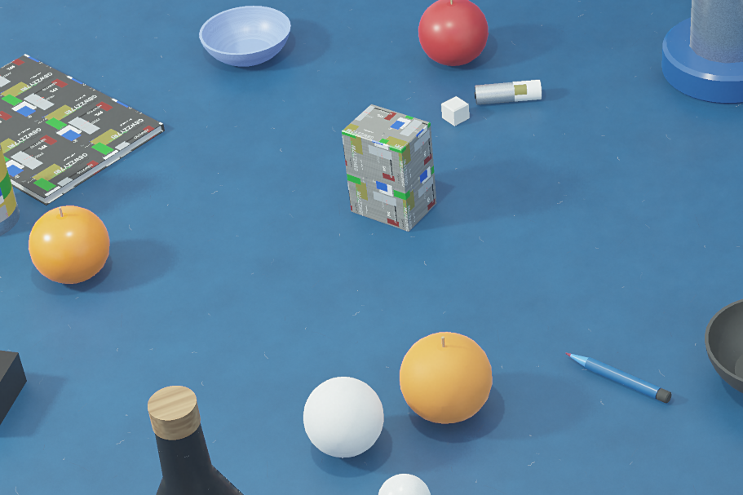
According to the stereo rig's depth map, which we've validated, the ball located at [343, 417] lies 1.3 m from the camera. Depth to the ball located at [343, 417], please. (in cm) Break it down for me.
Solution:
Depth = 130.0 cm, as given
So the depth is 130.0 cm.
